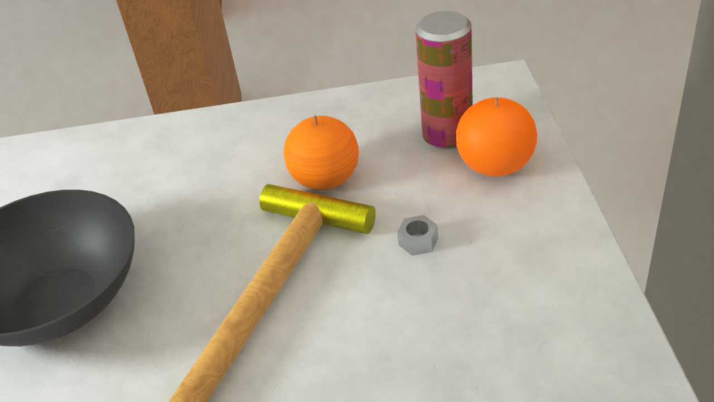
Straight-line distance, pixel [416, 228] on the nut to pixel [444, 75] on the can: 15.1 cm.
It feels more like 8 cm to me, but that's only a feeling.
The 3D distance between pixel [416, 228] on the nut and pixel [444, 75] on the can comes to 15.1 cm.
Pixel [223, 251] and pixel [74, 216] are 14.6 cm apart.
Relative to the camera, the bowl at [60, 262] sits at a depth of 75.6 cm.
